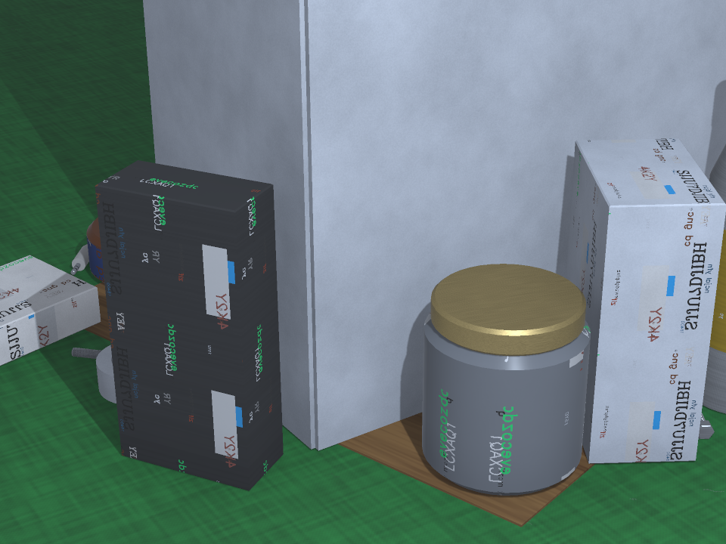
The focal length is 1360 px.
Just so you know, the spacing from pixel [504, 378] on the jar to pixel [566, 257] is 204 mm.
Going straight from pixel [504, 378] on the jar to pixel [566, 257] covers 204 mm.
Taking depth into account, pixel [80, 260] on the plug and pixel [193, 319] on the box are 387 mm apart.
